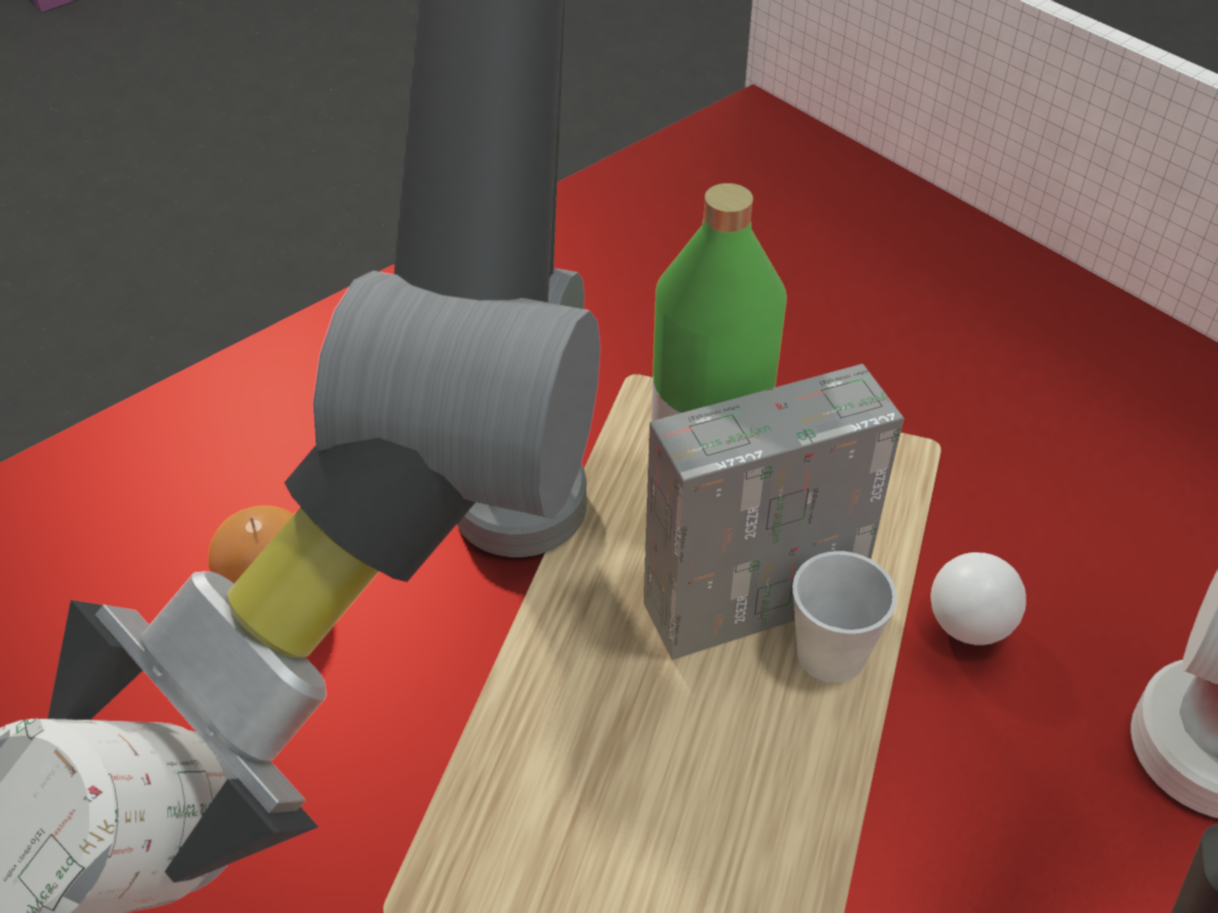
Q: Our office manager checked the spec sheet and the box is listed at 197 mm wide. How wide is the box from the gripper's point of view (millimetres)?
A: 197 mm
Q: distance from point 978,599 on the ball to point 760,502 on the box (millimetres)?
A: 212 mm
